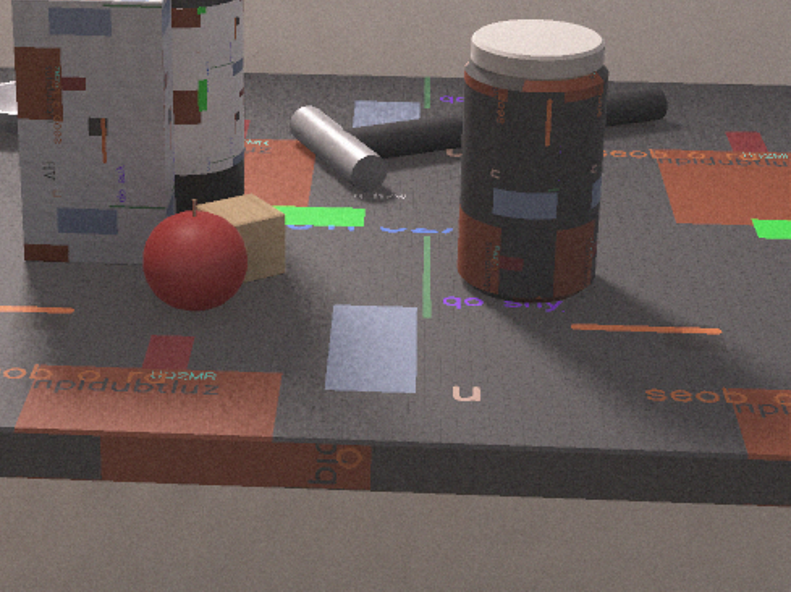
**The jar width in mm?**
Around 82 mm across.

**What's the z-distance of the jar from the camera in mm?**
It's about 1124 mm away.

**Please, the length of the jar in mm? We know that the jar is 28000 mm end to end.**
I think there's been a mix-up: it looks like 167 mm, not 28000 mm.

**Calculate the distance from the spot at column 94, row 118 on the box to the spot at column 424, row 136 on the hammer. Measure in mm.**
Approximately 296 mm.

